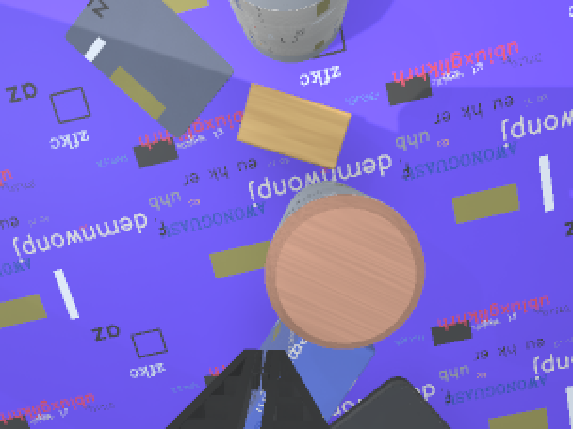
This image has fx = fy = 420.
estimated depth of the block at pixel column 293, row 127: 21.8 cm
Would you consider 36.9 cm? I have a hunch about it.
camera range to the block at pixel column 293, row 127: 21.8 cm
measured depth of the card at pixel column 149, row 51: 26.1 cm
